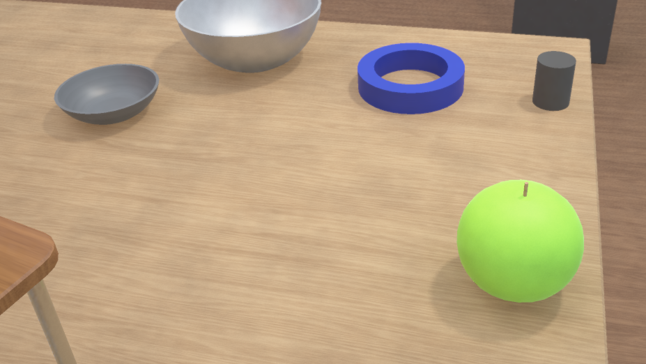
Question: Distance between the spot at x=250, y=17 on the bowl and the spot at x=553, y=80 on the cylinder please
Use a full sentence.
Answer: A straight line from the spot at x=250, y=17 on the bowl to the spot at x=553, y=80 on the cylinder would be 37 centimetres long.

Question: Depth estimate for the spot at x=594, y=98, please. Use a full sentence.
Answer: Relative to the camera, the spot at x=594, y=98 sits at a depth of 205.1 centimetres.

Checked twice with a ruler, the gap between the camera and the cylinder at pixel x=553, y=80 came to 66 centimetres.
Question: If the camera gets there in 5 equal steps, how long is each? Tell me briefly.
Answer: That would be 13.2 centimetres.

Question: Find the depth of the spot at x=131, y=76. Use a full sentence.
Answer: The spot at x=131, y=76 has a depth from the camera of 75 centimetres.

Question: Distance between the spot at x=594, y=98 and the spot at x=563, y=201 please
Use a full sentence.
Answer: As the crow flies, the spot at x=594, y=98 to the spot at x=563, y=201 is 174.7 centimetres.

